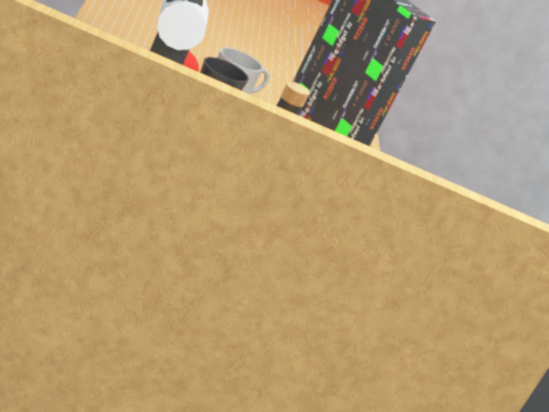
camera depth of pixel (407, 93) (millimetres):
4126
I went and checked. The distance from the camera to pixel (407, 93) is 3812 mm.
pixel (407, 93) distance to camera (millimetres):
3812
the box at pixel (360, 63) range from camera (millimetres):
1936
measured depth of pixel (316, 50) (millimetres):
2003
